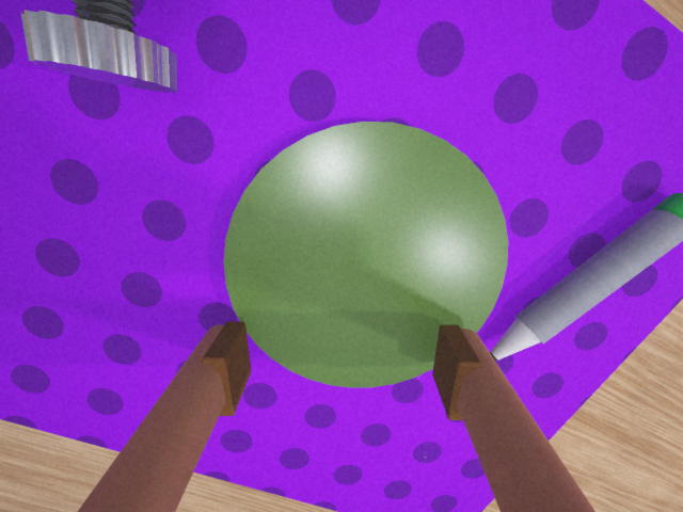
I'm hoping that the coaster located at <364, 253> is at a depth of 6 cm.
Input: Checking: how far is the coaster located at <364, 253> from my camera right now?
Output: 10 cm
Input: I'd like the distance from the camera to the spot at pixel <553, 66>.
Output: 9 cm
